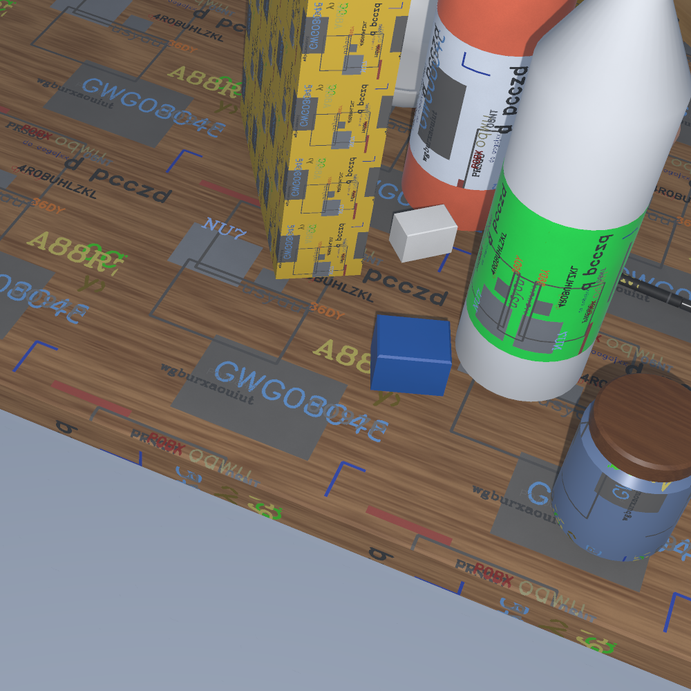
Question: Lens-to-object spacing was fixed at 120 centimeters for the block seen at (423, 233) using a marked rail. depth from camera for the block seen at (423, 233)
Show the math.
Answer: Distance = 120.0 cm (your figure)
Answer: 120.0 cm
